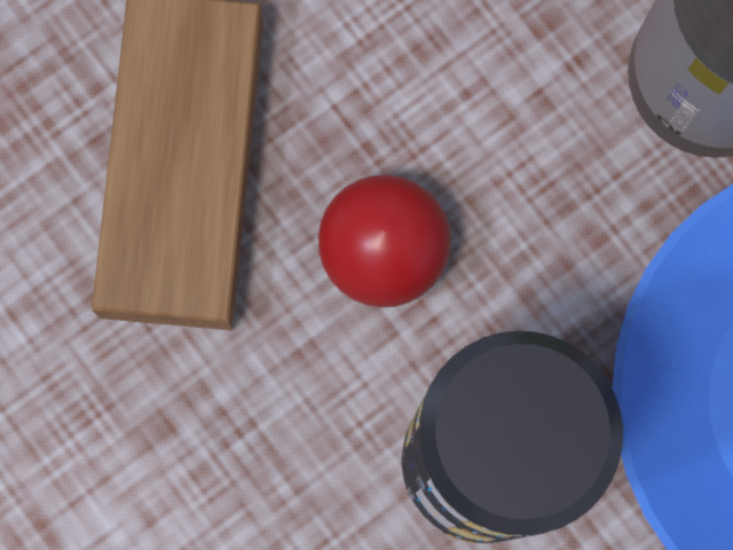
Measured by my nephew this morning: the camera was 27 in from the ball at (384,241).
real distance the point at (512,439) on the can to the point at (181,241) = 7.6 in.
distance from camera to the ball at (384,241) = 27 in.
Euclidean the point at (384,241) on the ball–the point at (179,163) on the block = 3.5 in.
